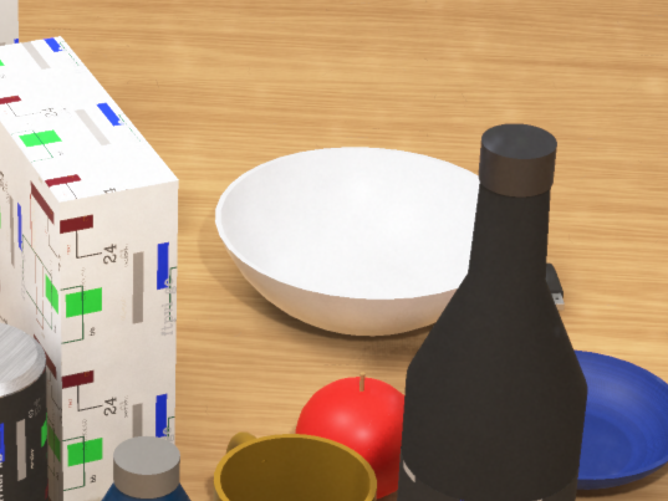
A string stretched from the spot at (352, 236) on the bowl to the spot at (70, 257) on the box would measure 38.1 cm.
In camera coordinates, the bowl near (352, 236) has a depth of 151.6 cm.
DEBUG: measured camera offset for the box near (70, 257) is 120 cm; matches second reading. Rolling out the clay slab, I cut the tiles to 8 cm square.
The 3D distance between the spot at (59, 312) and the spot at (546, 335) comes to 26.4 cm.
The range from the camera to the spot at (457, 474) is 108.6 cm.
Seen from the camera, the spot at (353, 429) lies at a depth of 131.2 cm.
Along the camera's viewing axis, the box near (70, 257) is 120 cm out.
